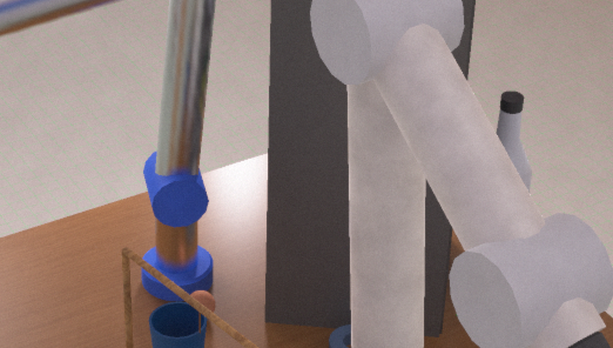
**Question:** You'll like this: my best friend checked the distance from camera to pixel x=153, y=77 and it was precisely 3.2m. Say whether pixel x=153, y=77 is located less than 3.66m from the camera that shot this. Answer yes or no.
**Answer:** yes

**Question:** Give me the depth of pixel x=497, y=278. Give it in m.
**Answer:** approximately 1.1m

